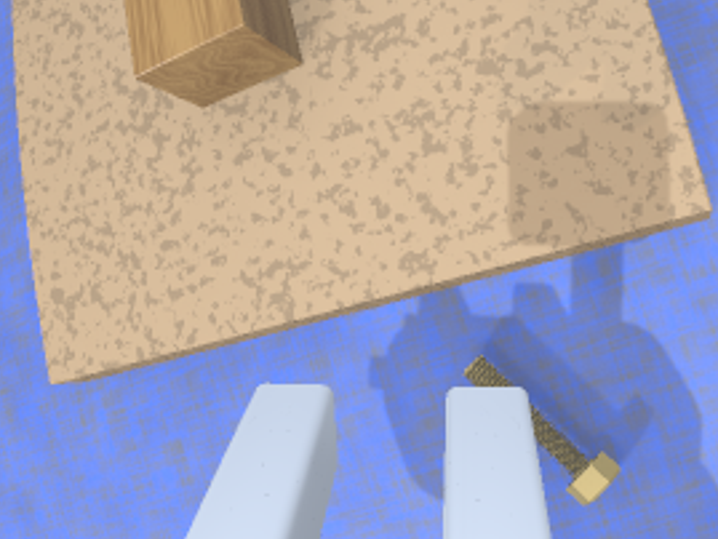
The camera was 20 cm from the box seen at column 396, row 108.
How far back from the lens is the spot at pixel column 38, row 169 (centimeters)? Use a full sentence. The distance from the camera to the spot at pixel column 38, row 169 is 24.5 cm.
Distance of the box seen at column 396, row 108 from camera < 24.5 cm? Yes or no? Yes
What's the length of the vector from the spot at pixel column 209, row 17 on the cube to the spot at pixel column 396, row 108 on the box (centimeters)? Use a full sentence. From the spot at pixel column 209, row 17 on the cube to the spot at pixel column 396, row 108 on the box it is 5.2 cm.
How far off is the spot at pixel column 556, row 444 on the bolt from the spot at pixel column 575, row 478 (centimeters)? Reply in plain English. Straight-line distance, the spot at pixel column 556, row 444 on the bolt to the spot at pixel column 575, row 478: 1 cm.
